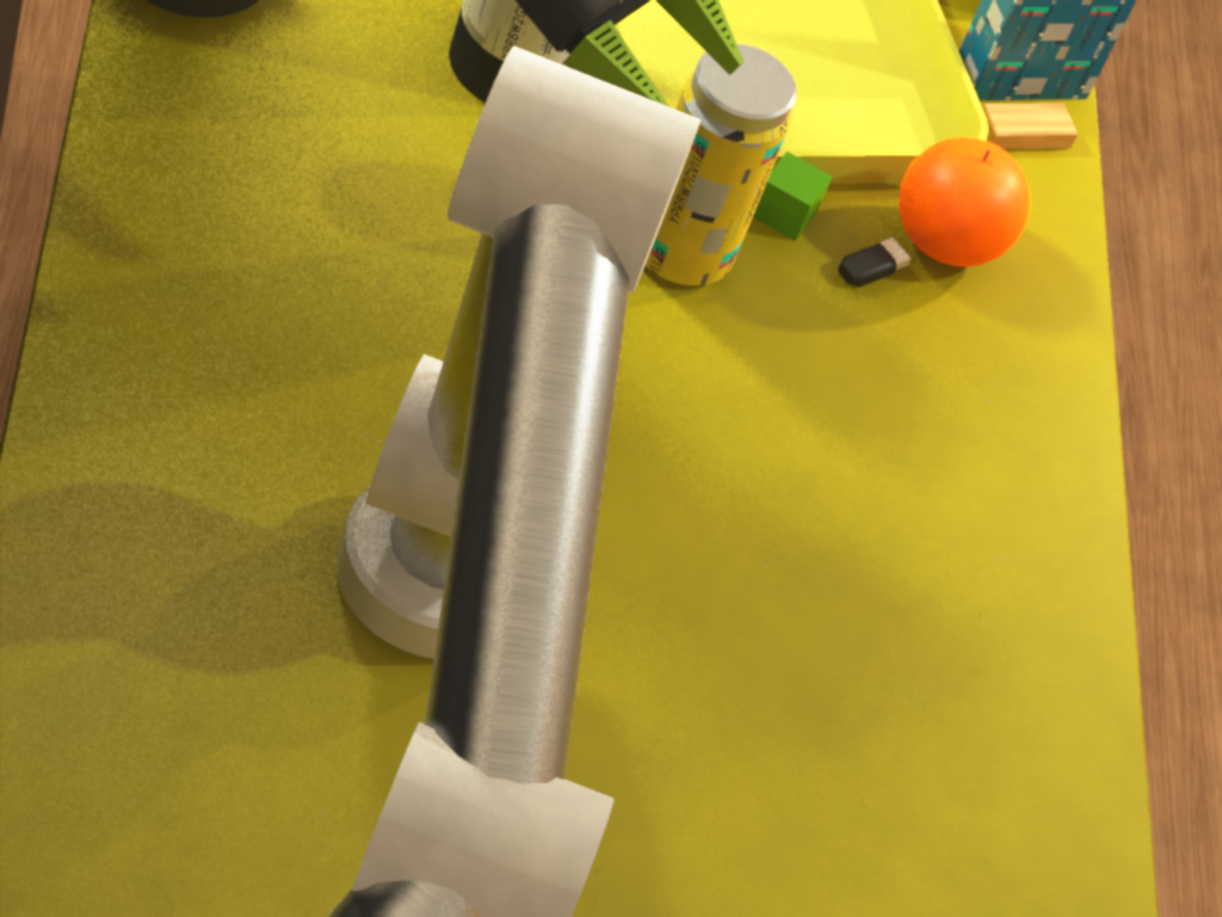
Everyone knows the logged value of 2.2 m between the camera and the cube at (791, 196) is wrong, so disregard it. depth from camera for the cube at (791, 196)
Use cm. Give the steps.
True span ≈ 3.5 cm
Edge pixels: (767, 183), (816, 210)
Apparent span = √((816 − 767)² + (210 − 183)²) = 56 px
Focal length ≈ 3380 px
Distance from the camera = focal length × true span / apparent span = 3380 × 3.5 / 56 = 211.2 cm
